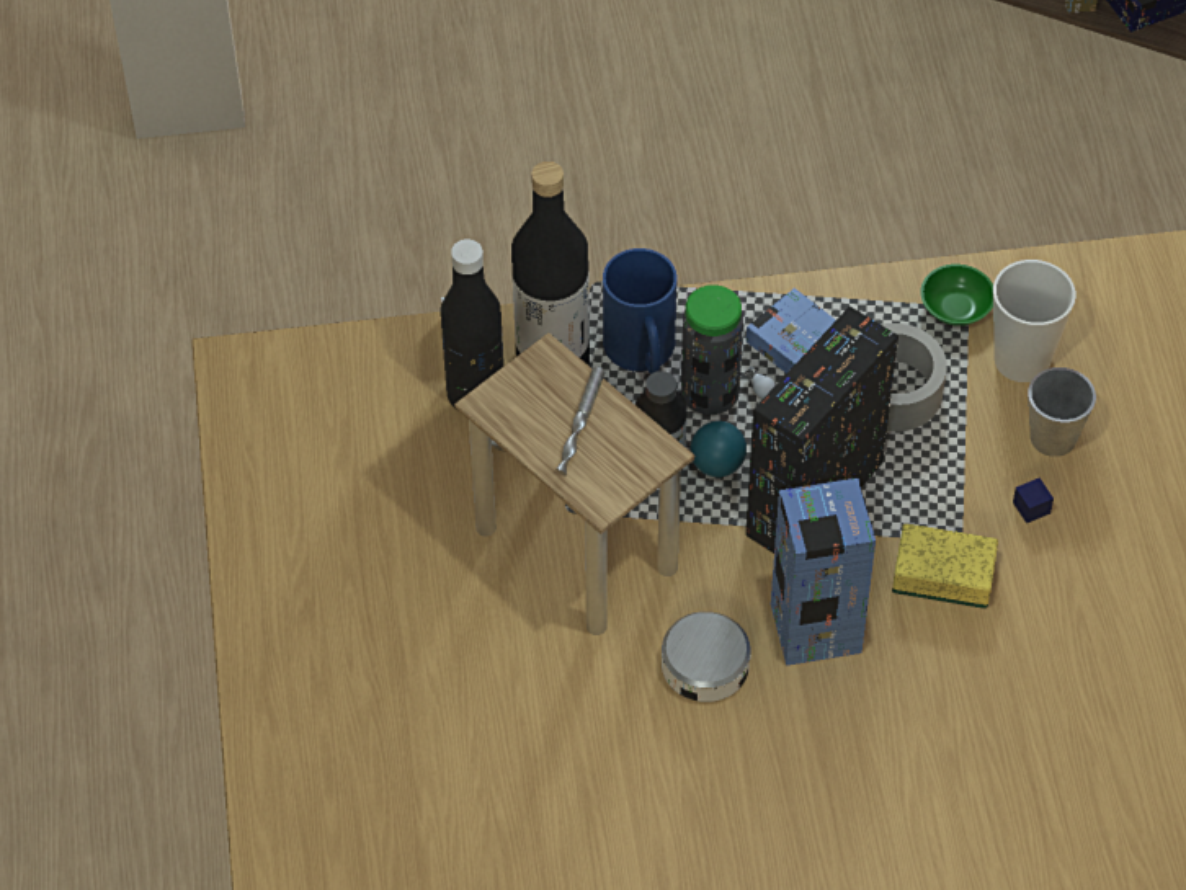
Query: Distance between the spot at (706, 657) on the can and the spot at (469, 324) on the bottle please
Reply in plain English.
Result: approx 0.4 m
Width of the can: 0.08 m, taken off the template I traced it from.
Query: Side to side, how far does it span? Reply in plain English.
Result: 0.08 m
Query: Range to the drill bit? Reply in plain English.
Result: Depth: 2.79 m.
